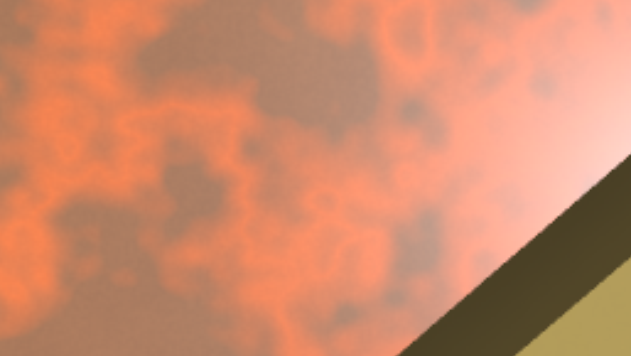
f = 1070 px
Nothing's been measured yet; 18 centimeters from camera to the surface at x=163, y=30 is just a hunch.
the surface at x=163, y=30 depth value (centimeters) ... 13.7
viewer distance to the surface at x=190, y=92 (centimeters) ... 13.8
